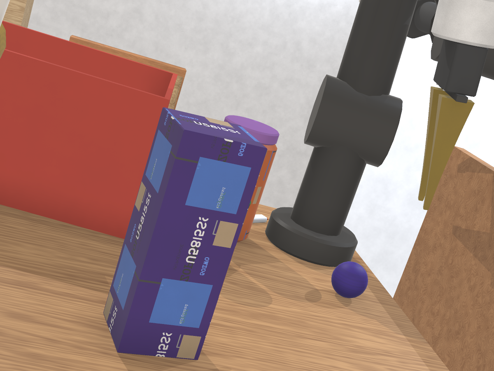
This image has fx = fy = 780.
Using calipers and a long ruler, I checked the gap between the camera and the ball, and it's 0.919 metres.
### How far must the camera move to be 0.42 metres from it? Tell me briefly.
That comes to 0.499 metres.

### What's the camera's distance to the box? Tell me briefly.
0.635 metres.

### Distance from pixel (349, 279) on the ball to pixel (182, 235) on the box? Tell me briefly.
0.34 metres

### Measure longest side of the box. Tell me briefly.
0.208 metres end to end.

